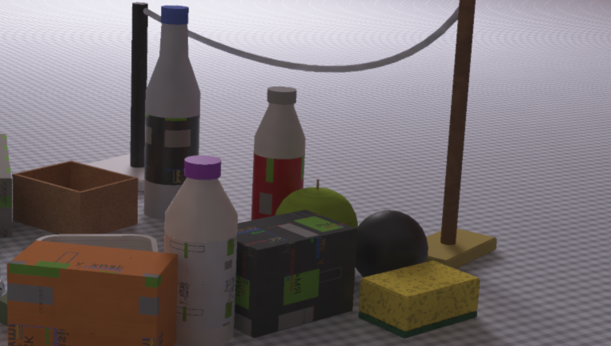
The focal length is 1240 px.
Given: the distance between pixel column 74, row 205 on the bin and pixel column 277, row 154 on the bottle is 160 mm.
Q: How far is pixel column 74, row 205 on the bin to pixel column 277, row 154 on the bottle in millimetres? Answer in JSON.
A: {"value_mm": 160}
